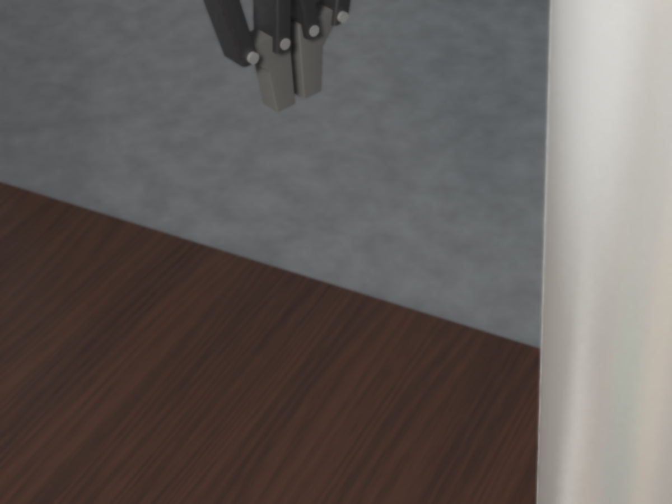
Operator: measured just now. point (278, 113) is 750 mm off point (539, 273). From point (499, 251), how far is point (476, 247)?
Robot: 42 mm.
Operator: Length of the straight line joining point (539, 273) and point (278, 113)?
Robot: 750 mm.
